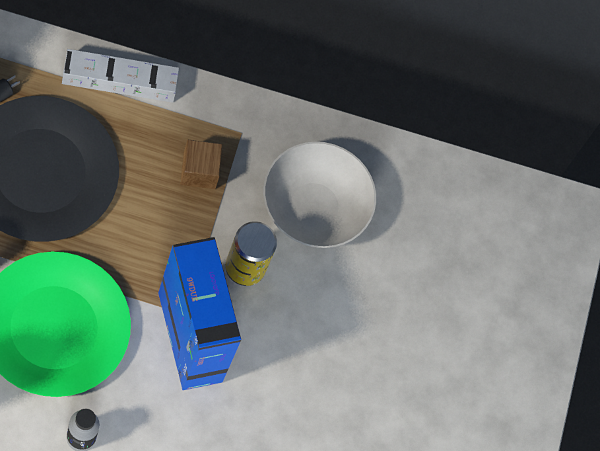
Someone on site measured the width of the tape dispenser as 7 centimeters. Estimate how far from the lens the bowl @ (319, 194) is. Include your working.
Physical size ≈ 18.1 cm
Edges: (263, 194), (375, 194)
Size in the image = 375 - 263 = 112 px
Focal length ≈ 2060 px
Depth = focal length * physical size / size in the image = 2060 * 18.1 / 112 = 332.9 cm
